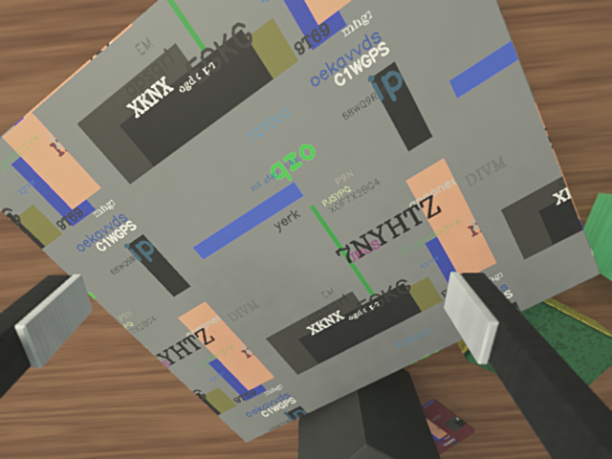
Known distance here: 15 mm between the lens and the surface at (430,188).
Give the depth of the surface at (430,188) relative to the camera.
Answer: 15 mm can't be right. It looks like about 15.2 cm.
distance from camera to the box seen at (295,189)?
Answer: 15.2 cm
